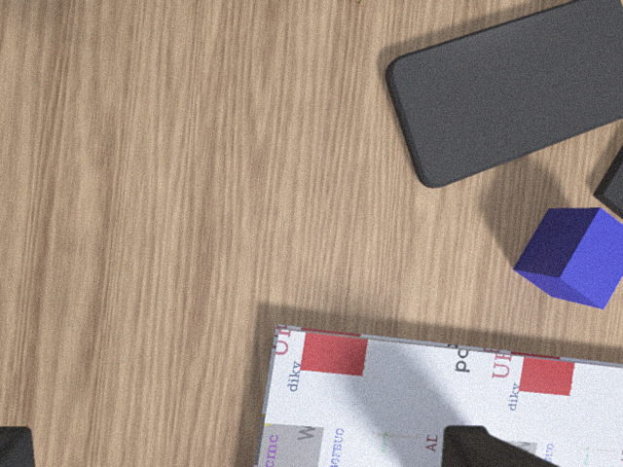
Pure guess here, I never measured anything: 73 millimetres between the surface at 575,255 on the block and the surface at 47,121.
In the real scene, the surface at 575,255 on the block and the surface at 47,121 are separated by 264 millimetres, point to point.
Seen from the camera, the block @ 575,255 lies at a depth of 249 millimetres.
